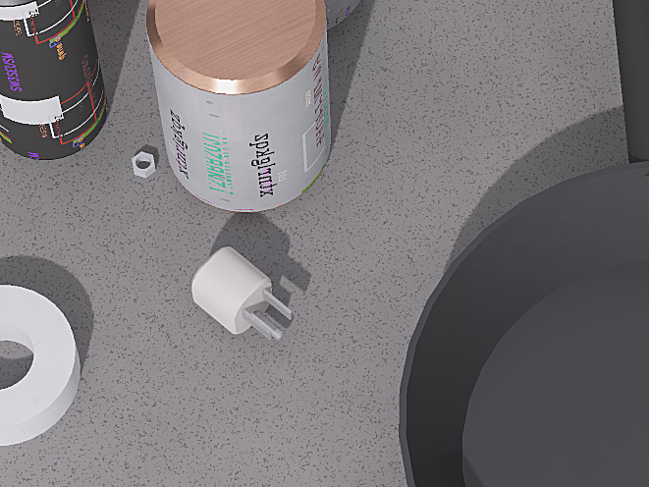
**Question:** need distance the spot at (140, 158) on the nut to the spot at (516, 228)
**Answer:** 0.178 m

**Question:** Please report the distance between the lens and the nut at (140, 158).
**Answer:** 1.068 m

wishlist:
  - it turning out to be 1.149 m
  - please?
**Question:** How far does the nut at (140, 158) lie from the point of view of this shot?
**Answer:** 1.068 m

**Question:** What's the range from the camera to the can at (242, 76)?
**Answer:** 0.961 m

